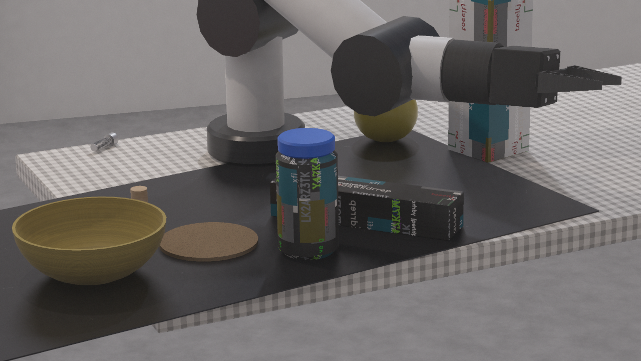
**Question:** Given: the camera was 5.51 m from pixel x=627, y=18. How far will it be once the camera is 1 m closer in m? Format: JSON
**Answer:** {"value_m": 4.51}

